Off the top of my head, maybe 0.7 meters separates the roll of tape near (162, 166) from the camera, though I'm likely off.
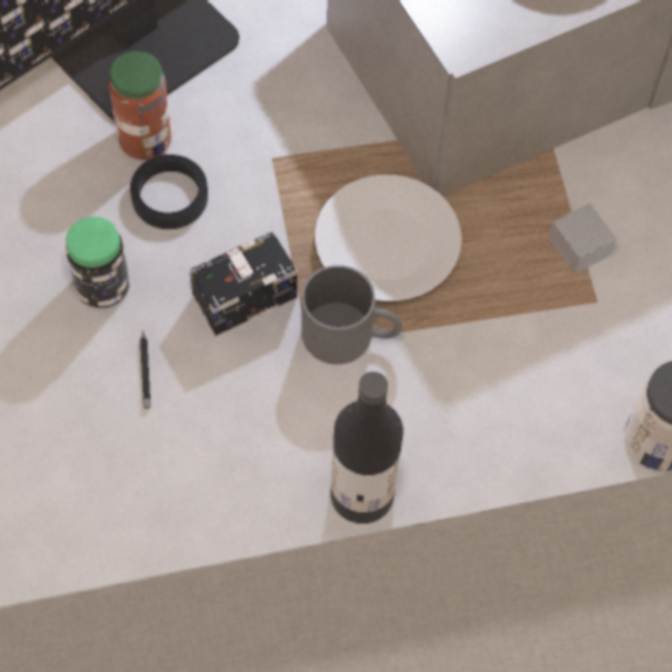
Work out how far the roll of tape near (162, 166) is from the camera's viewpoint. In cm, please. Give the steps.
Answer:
Physical size: about 9.8 cm
Opposite edges: (130, 191), (207, 191)
Size in the image = 207 - 130 = 77 px
Focal length: about 1610 px
Depth = focal length * physical size / size in the image = 1610 * 9.8 / 77 = 204.9 cm
